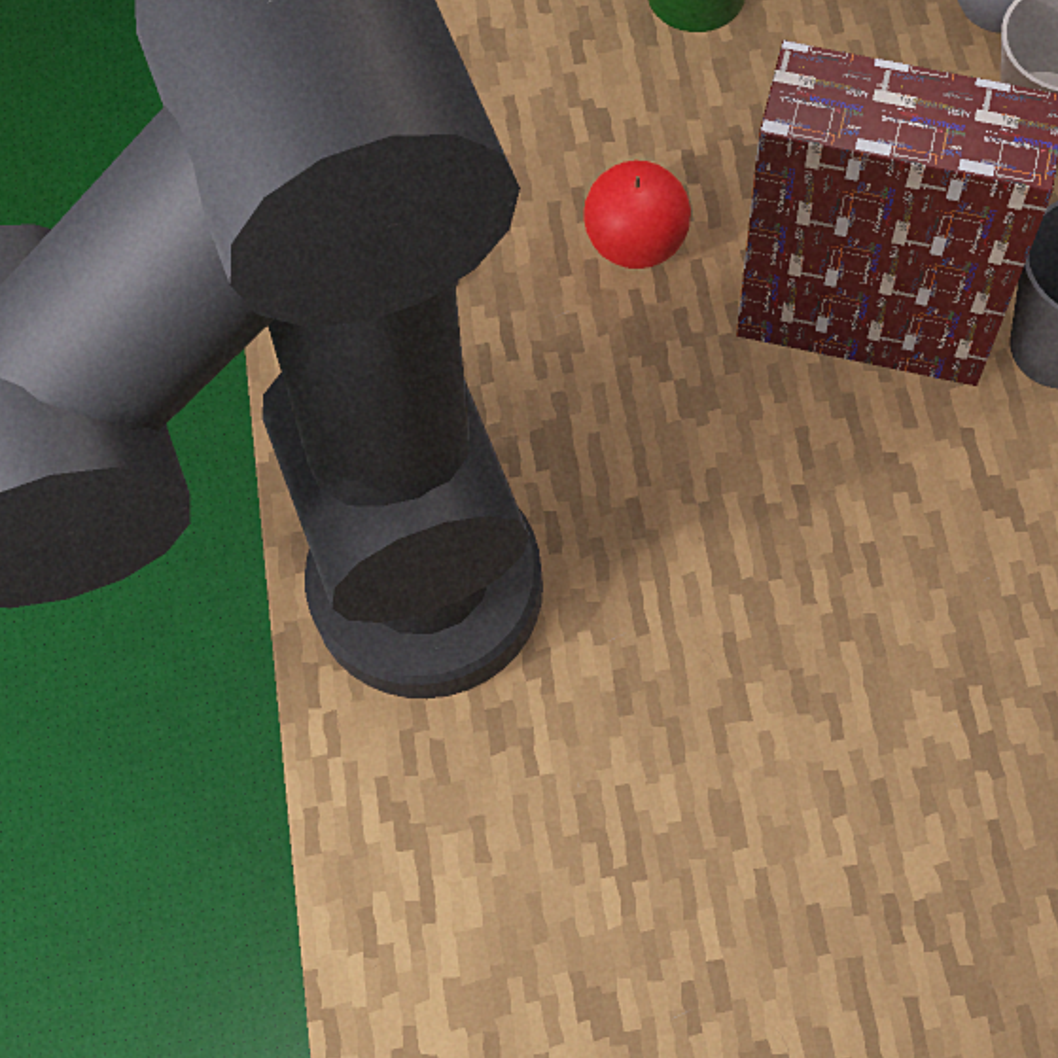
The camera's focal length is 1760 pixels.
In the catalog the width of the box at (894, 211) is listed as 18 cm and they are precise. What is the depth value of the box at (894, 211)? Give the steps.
Actual size = 18.0 cm, as given
Edge pixels: (754, 187), (1032, 243)
Apparent size = √((1032 − 754)² + (243 − 187)²) = 284 px
Distance = focal length × actual size / apparent size = 1760 × 18.0 / 284 = 111.5 cm
